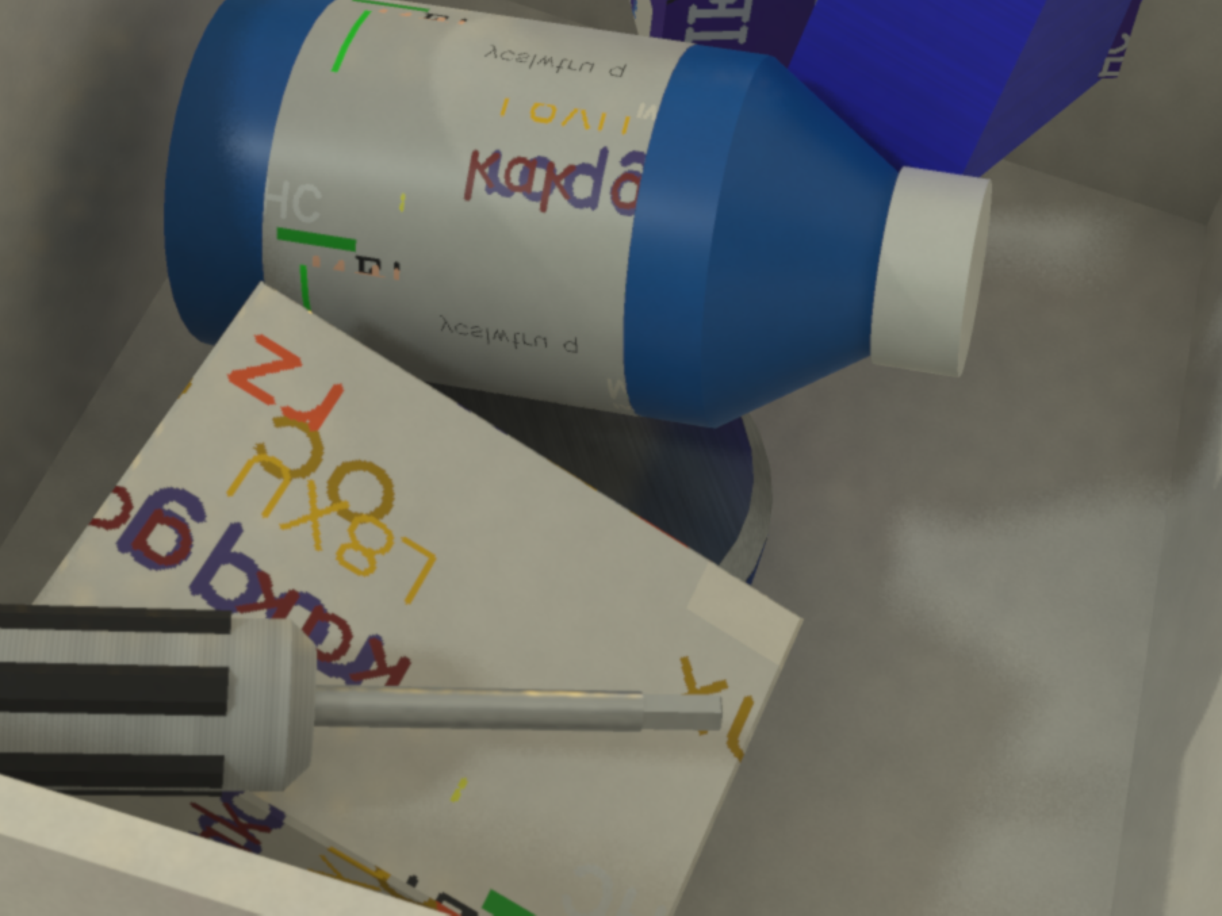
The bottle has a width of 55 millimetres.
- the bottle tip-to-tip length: 117 millimetres
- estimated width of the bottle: 55 millimetres
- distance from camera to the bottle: 343 millimetres
